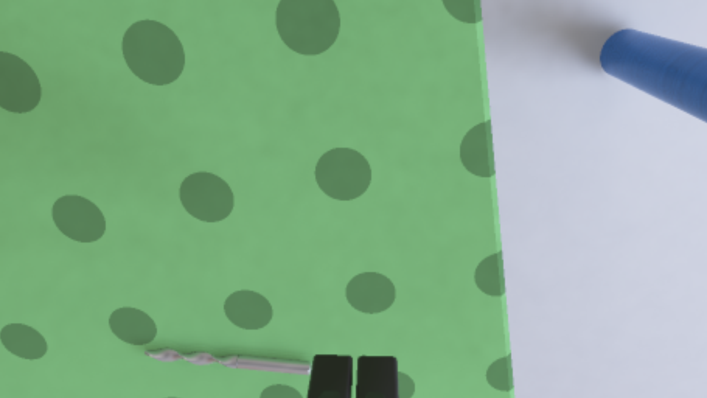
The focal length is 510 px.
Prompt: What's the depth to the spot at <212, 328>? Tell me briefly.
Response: I'd estimate 181 mm.

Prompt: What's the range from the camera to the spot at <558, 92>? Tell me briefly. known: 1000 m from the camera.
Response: I think there's been a mix-up: it looks like 1031 mm, not 1000 m.

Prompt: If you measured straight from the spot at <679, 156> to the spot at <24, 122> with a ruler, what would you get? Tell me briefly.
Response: About 1209 mm apart.

